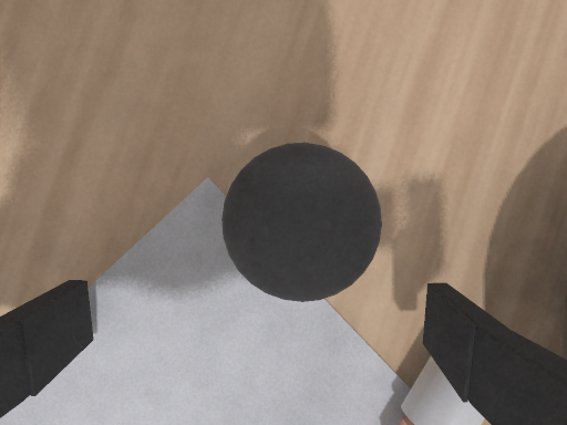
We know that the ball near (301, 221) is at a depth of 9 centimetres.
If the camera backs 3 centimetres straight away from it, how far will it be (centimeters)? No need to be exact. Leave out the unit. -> 12
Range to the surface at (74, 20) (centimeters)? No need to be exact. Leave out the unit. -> 14
